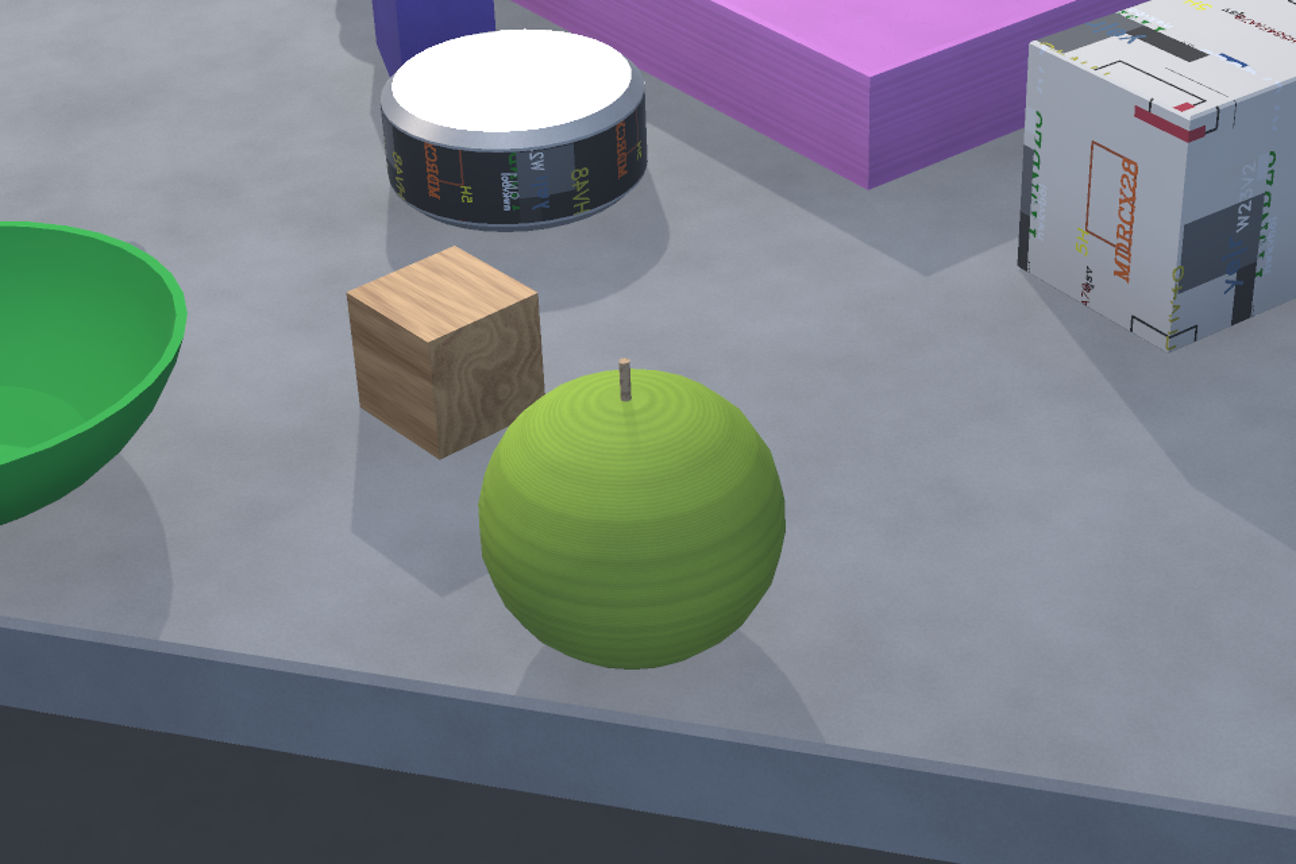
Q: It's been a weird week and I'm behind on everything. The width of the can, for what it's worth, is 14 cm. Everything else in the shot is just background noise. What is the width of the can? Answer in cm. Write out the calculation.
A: Real size = 14.0 cm (as stated)
There's nothing to calculate: the width is 14.0 cm.
